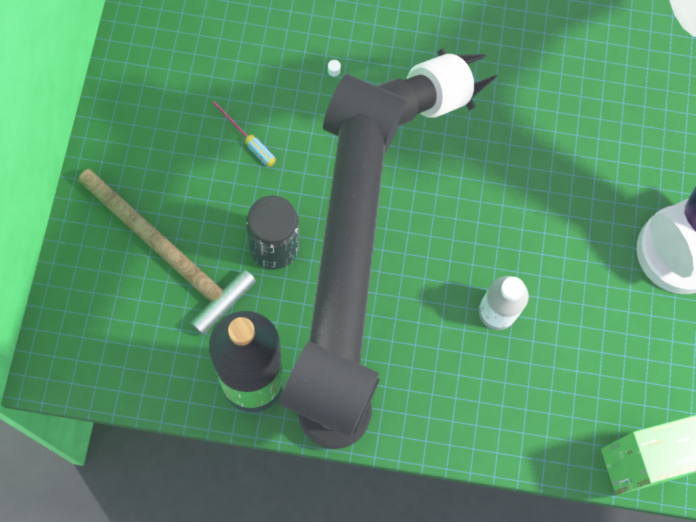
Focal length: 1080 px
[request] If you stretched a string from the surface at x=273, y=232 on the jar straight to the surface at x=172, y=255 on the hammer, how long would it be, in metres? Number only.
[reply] 0.18
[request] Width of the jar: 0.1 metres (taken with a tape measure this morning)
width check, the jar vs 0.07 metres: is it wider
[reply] yep
